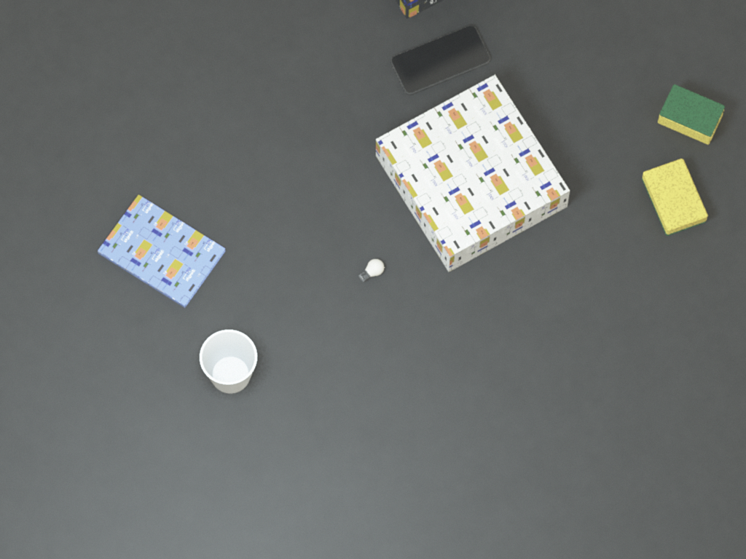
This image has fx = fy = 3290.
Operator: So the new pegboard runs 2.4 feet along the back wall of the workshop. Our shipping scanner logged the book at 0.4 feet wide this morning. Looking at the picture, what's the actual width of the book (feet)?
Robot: 0.4 feet
